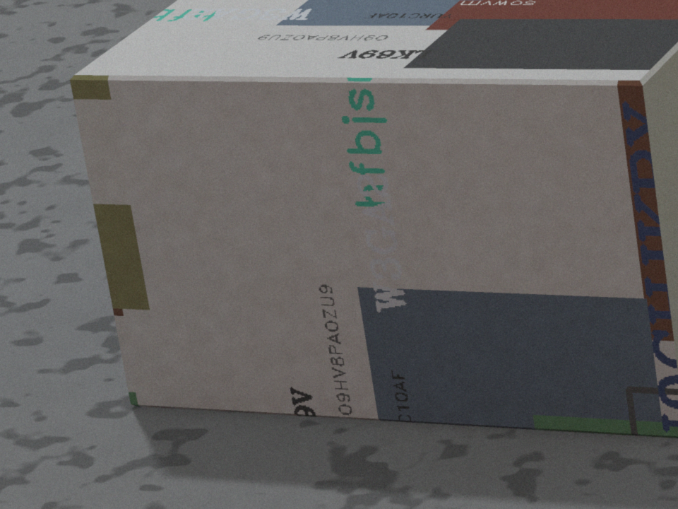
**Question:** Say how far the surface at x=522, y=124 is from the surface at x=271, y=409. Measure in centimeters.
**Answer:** 9.3 cm

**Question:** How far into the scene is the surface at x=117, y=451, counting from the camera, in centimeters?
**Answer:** 71.8 cm

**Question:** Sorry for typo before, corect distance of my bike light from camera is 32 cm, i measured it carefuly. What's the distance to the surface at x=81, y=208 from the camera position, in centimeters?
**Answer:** 85.8 cm

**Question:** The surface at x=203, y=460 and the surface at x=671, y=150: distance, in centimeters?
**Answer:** 11.8 cm

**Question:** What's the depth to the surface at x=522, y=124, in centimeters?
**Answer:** 66.9 cm

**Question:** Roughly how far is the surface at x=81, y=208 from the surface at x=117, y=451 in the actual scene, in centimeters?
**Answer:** 15 cm

